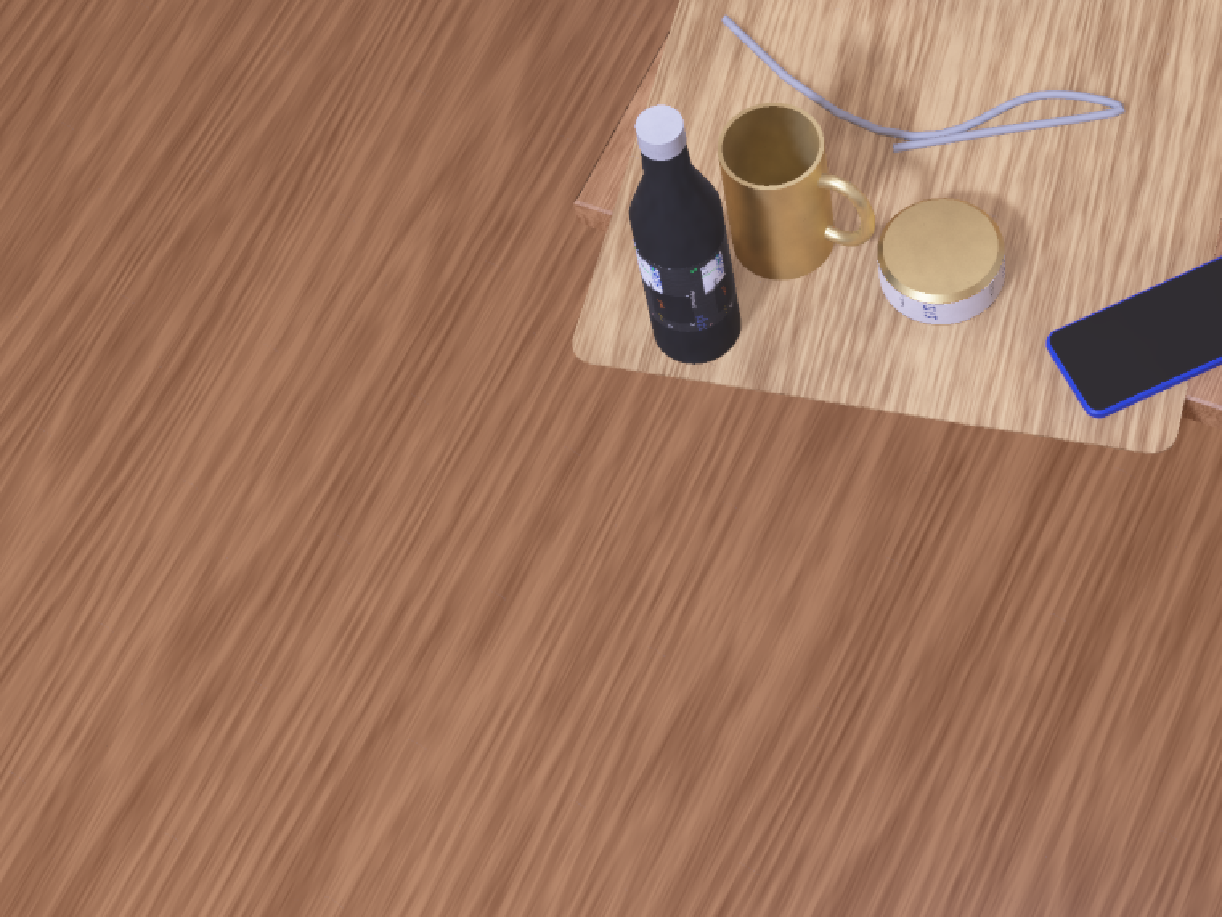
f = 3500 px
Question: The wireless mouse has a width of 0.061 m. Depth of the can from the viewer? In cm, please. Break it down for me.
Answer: Actual size: about 8.3 cm
Endpoints: (879, 261), (1004, 261)
Apparent size = 1004 - 879 = 125 px
Depth = focal length * actual size / apparent size = 3500 * 8.3 / 125 = 232.4 cm
